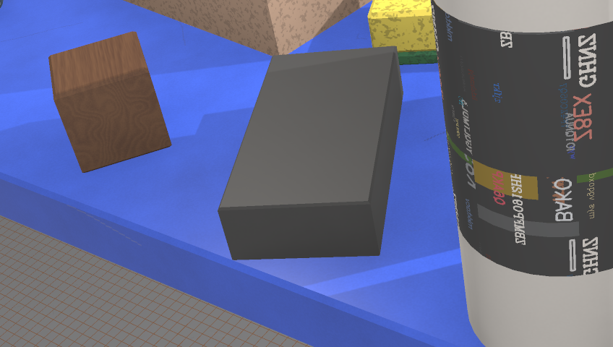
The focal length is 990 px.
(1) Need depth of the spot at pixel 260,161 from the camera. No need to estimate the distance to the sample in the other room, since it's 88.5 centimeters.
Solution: 36.1 centimeters
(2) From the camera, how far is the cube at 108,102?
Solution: 40.6 centimeters
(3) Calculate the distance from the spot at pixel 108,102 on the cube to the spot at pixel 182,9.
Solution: 12.3 centimeters
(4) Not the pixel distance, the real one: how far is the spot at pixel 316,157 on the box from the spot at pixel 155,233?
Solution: 7.2 centimeters
